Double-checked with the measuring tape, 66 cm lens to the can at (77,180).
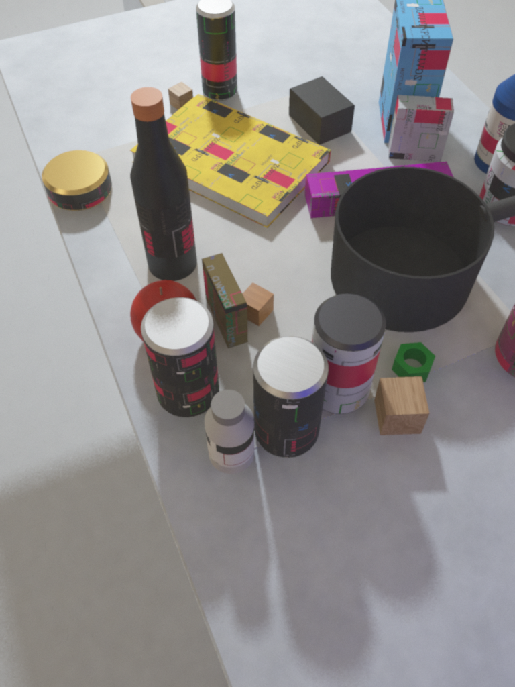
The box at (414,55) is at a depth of 64.8 cm.
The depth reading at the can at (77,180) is 66 cm.
